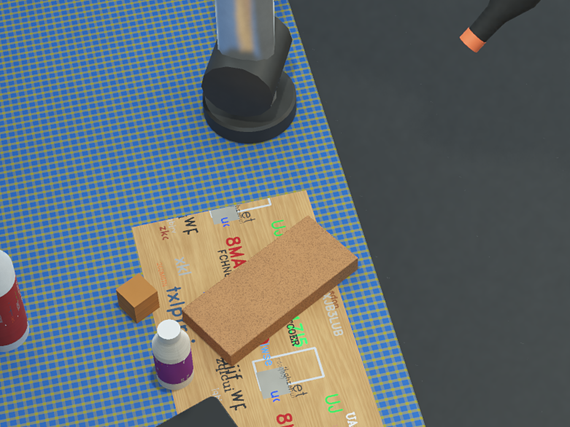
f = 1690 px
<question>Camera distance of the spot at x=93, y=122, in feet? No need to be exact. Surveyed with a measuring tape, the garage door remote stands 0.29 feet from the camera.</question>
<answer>Close to 8 feet.</answer>
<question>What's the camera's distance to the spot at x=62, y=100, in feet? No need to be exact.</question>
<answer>The depth is 8 feet.</answer>
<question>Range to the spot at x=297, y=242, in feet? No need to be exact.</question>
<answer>Looks like 8 feet.</answer>
